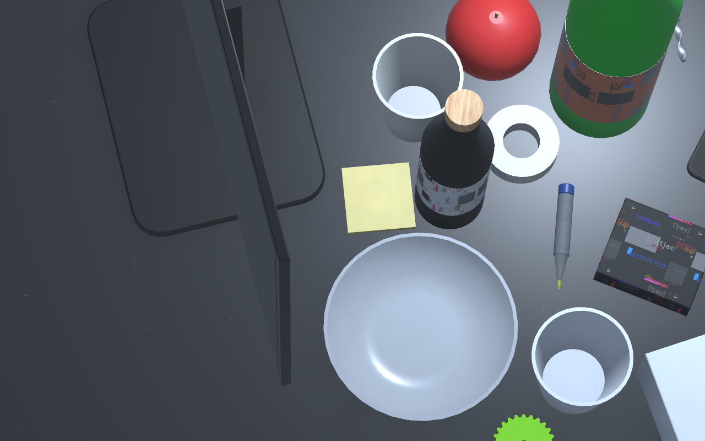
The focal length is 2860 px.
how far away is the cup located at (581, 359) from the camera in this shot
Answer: It's about 2.42 metres away.
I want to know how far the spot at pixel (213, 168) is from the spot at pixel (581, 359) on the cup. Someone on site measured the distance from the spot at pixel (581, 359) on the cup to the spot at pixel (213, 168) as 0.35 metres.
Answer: Based on your figure, 0.35 metres.
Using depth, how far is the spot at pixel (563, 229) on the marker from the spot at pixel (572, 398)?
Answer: It comes to 0.14 metres.
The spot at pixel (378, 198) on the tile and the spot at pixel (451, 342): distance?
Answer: 0.14 metres
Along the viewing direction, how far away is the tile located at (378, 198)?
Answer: The depth is 2.43 metres.
